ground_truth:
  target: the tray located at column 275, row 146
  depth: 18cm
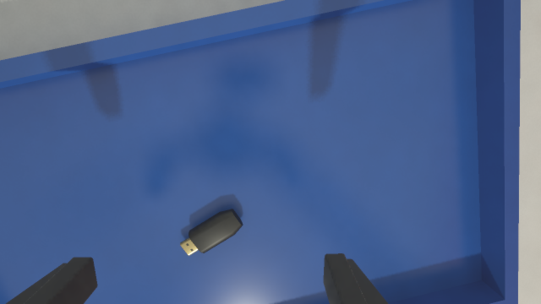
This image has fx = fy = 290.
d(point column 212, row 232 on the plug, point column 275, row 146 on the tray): 6.6cm
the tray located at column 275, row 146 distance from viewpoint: 18cm
